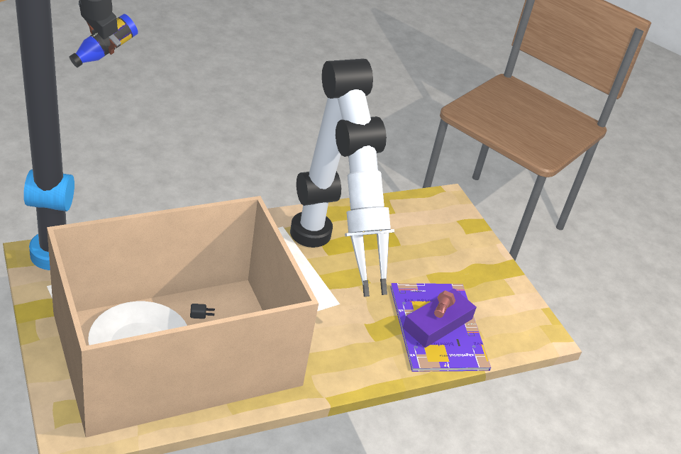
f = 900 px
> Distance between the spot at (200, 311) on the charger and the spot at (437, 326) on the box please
47 centimeters.
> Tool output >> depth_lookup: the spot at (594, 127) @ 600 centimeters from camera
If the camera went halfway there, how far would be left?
300 centimeters.
